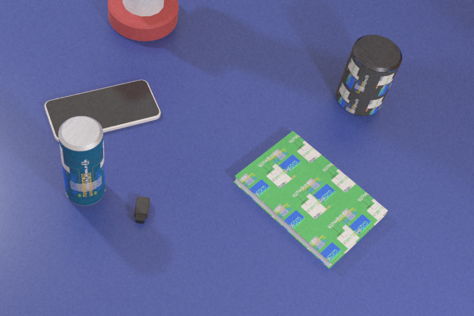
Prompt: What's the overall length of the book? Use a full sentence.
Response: The longest visible dimension of the book is 0.182 meters.

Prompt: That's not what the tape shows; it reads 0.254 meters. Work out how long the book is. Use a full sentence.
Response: The true length of the book, not its pixel size, is 0.254 meters.

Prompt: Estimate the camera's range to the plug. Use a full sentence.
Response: The plug has a depth from the camera of 1.312 meters.

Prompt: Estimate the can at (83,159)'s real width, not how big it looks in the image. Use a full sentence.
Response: The physical width of the can at (83,159) comes out to 0.071 meters.

